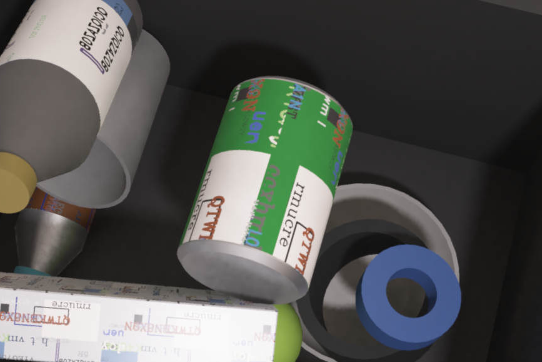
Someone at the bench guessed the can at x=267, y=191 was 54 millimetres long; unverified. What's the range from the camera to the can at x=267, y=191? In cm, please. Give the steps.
Real size ~ 12.6 cm
Endpoints: (233, 297), (305, 82)
Size in the image = sqrt((305 - 233)**2 + (297 - 82)**2) = 227 px
Focal length ~ 990 px
Depth = focal length * real size / size in the image = 990 * 12.6 / 227 = 55.0 cm
